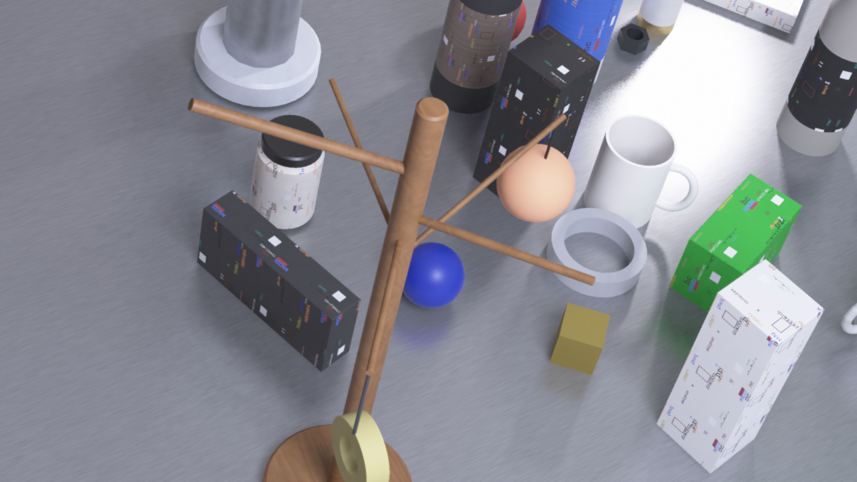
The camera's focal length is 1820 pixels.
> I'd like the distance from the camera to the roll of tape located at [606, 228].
Relative to the camera, the roll of tape located at [606, 228] sits at a depth of 1.94 meters.
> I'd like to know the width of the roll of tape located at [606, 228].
The width of the roll of tape located at [606, 228] is 0.1 meters.
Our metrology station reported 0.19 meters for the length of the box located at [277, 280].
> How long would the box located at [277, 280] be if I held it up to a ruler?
The true length of the box located at [277, 280], not its pixel size, is 0.19 meters.
